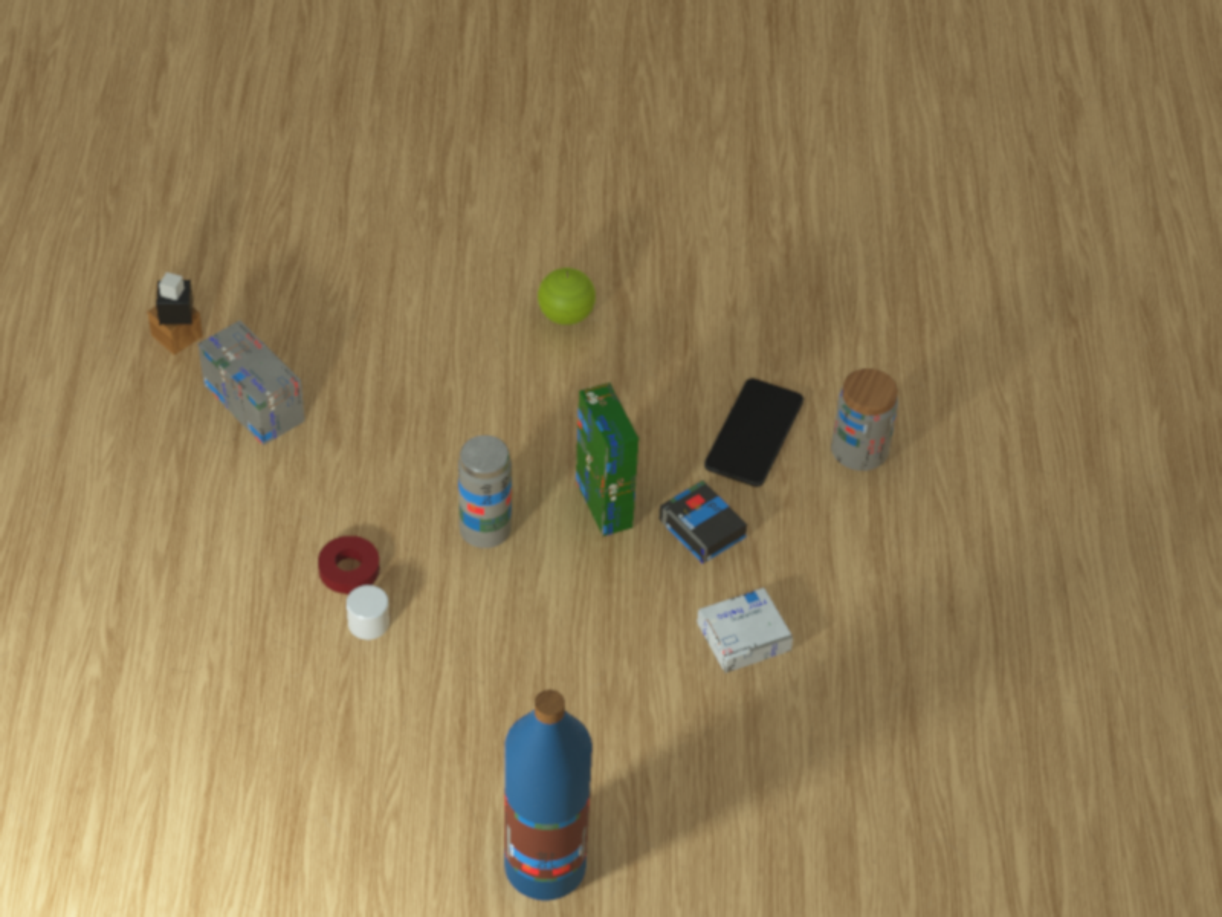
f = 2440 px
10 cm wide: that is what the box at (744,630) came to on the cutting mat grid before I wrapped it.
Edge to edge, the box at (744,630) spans 10 cm.
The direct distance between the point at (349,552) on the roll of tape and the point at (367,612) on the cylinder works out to 13 cm.
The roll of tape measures 8 cm across.
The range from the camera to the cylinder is 308 cm.
